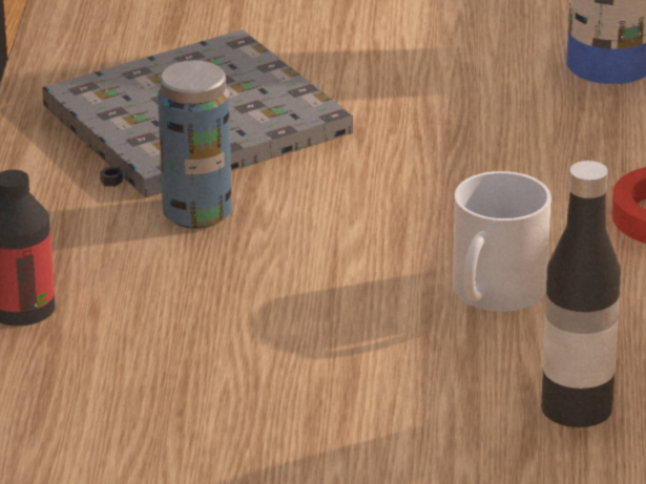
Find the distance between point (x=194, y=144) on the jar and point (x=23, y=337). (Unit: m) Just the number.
0.25
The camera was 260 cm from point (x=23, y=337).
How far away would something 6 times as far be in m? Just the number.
15.6
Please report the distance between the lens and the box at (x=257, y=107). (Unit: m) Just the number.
2.91
